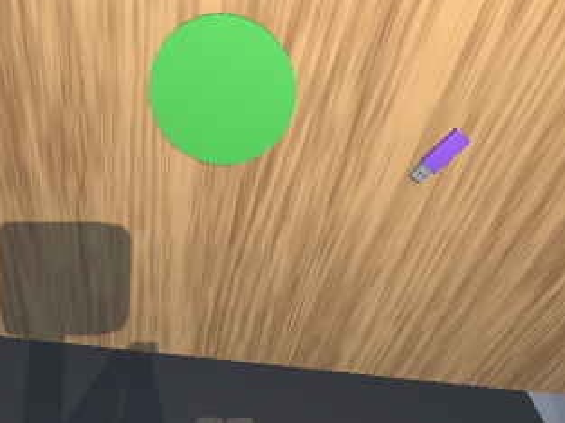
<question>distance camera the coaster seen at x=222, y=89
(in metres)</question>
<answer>0.313 metres</answer>
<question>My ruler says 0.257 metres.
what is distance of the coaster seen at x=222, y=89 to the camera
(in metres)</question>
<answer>0.257 metres</answer>
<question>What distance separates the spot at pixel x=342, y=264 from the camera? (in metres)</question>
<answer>0.339 metres</answer>
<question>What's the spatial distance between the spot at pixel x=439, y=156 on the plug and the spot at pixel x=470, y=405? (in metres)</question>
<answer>0.514 metres</answer>
